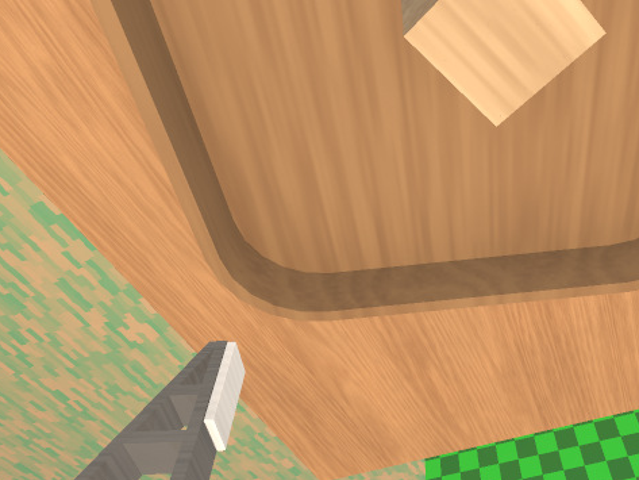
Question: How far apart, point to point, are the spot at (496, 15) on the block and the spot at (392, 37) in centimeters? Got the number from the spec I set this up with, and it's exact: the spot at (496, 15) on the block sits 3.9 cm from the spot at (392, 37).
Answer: 3.9 cm

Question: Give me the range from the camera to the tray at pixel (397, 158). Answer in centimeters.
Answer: 16.2 cm

